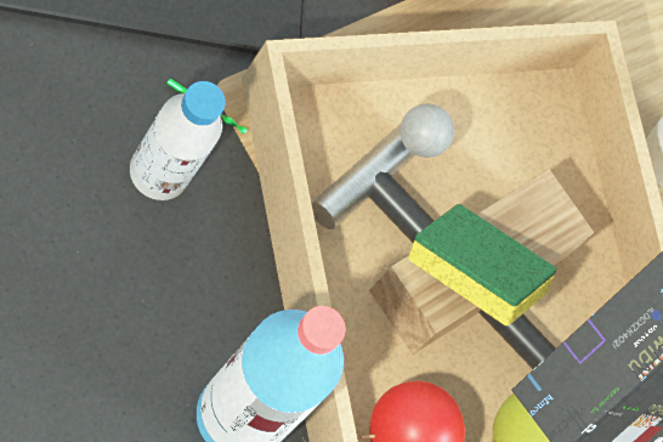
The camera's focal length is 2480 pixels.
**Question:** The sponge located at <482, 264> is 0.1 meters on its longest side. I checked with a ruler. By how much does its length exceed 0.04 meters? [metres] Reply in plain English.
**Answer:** It works out to 0.06 meters.

